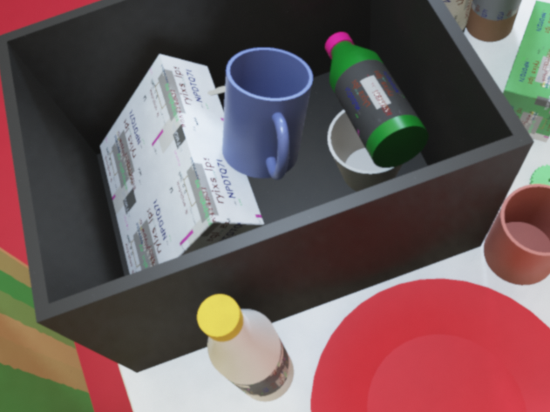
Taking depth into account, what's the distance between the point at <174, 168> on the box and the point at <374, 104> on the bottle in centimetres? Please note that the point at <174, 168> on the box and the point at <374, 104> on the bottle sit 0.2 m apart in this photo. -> 20 cm
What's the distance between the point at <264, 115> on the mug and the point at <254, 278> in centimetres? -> 13.7 cm
